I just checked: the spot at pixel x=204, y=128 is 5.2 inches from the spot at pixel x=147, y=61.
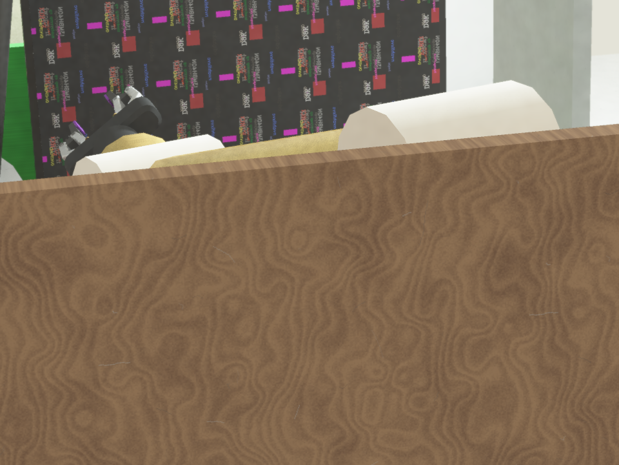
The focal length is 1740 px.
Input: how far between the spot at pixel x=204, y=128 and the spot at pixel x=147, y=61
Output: 5.2 inches.
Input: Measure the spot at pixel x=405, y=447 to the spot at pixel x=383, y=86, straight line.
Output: 55.9 inches.
